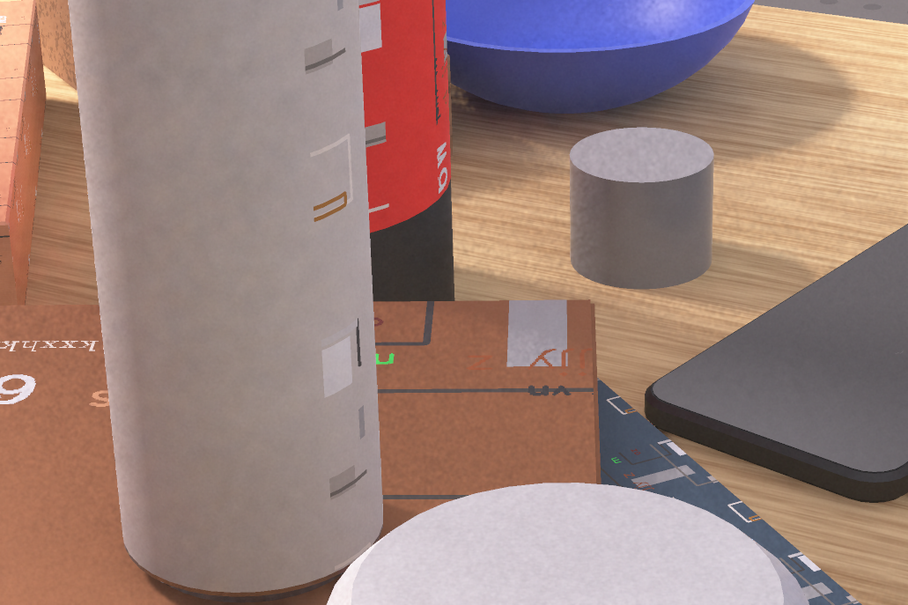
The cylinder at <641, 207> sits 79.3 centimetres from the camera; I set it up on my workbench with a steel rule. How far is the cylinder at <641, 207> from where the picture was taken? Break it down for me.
Distance from the camera = 79.3 cm (as stated)
There's nothing to calculate: the depth is 79.3 cm.
